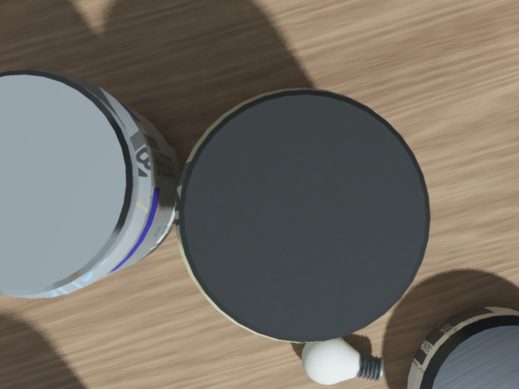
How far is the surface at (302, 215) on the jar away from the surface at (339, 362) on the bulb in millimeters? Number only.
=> 135
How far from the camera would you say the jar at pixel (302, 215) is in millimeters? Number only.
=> 233
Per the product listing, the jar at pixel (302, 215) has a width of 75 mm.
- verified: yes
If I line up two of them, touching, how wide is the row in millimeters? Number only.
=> 150
